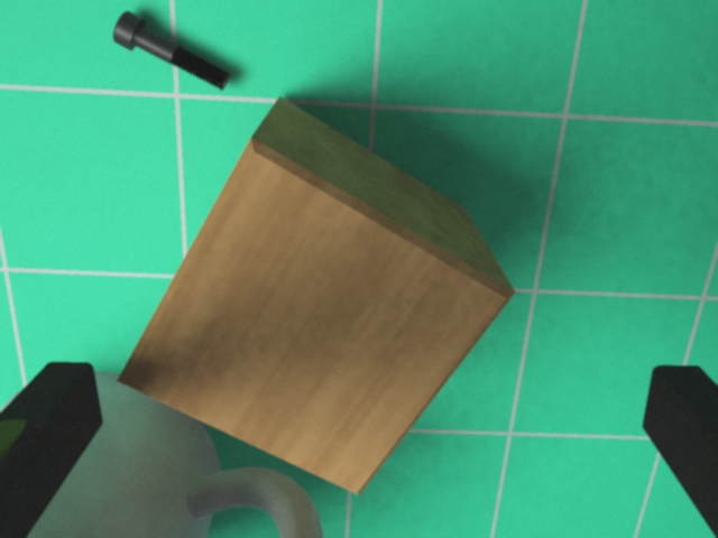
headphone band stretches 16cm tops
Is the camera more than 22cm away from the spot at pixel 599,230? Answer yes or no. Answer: no
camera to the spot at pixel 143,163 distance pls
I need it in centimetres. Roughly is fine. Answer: 16
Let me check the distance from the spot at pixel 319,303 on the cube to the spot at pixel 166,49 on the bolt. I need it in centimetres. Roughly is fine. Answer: 7
